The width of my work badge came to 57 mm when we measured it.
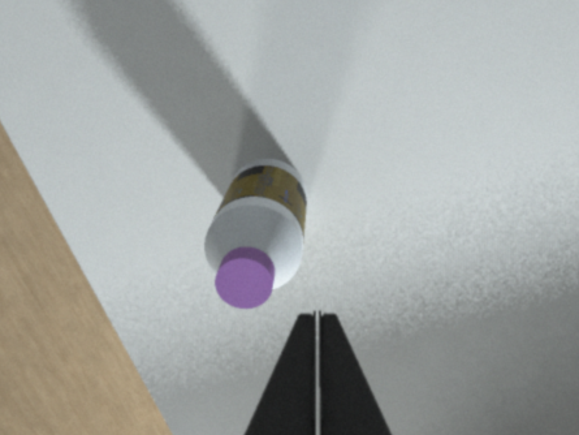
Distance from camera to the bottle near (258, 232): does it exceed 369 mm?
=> No.
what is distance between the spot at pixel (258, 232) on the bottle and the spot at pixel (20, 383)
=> Around 1628 mm.
